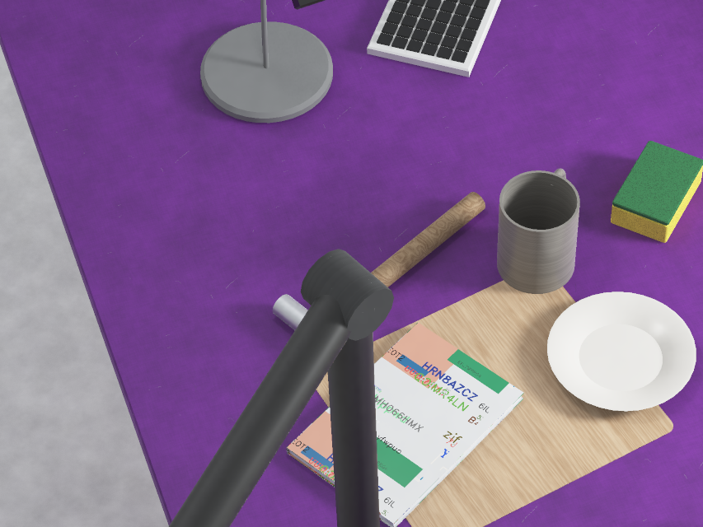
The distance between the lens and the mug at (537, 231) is 8.6 ft.
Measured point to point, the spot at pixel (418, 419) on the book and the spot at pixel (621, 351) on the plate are 0.8 ft apart.
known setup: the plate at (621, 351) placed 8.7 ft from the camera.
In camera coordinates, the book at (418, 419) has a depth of 8.5 ft.
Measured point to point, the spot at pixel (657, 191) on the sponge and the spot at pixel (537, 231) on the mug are 0.7 ft apart.
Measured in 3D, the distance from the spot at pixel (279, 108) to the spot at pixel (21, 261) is 3.5 ft.
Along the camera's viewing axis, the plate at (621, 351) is 8.7 ft out.
